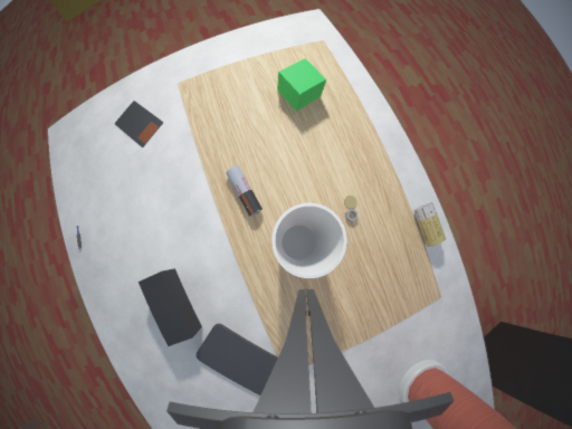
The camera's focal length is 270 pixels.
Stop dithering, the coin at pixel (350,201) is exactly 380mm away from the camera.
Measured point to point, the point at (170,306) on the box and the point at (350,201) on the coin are 285mm apart.
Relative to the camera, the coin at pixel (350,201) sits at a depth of 380mm.
